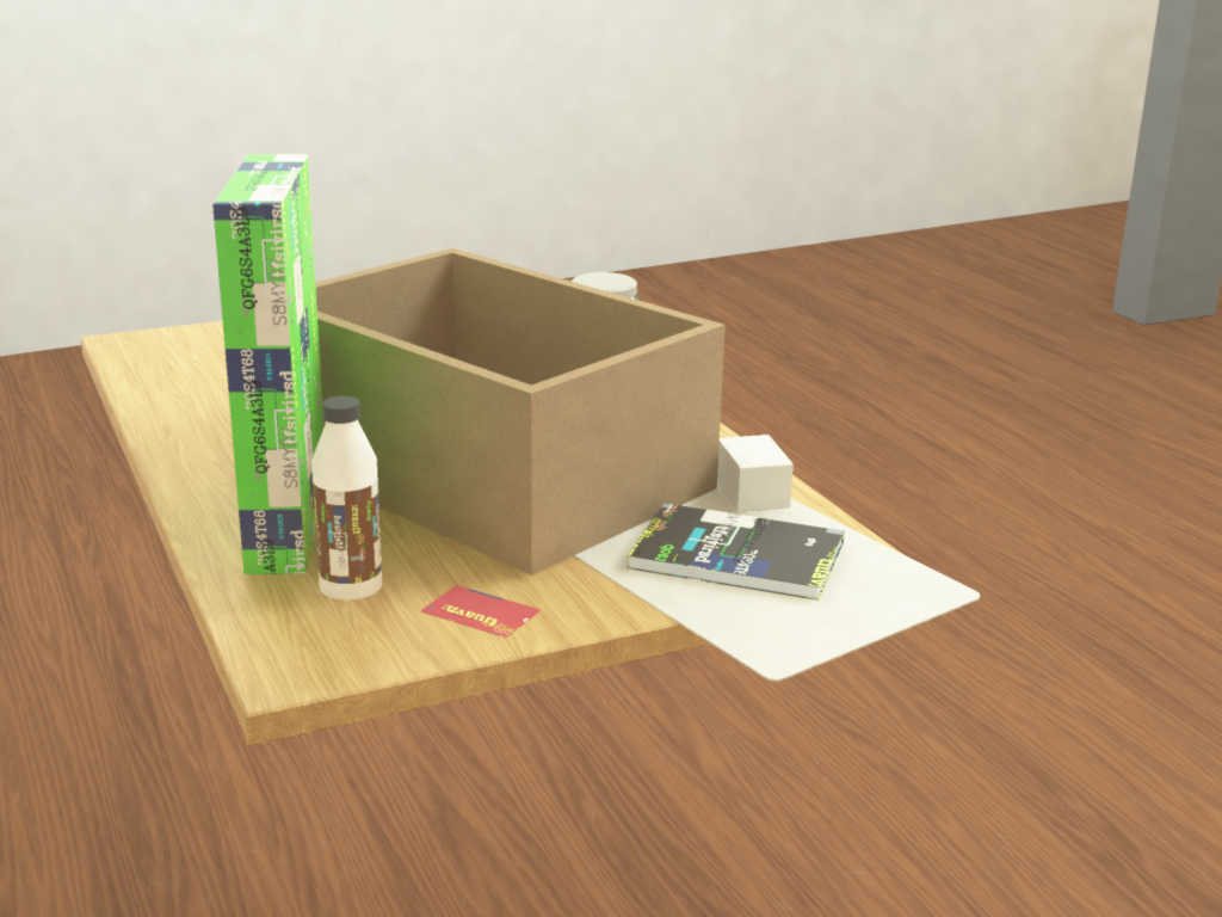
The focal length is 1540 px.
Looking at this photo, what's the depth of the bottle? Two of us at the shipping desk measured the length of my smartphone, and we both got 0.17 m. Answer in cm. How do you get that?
Actual size: about 17.5 cm
Opposite edges: (340, 396), (351, 599)
Size in the image = sqrt((351 - 340)^2 + (599 - 396)^2) = 203 px
Distance from the camera = focal length * actual size / size in the image = 1540 * 17.5 / 203 = 132.8 cm
